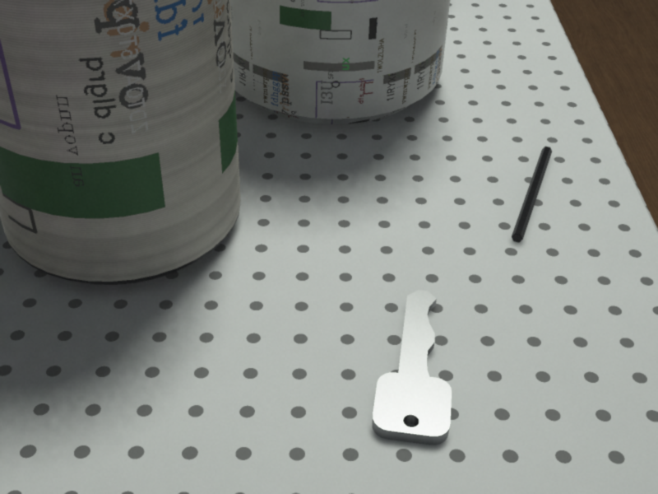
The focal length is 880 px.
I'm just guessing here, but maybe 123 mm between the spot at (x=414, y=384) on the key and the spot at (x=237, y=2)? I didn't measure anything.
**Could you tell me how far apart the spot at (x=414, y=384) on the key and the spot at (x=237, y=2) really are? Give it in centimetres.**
around 15.7cm

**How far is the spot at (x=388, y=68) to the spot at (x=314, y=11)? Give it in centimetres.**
around 3.5cm

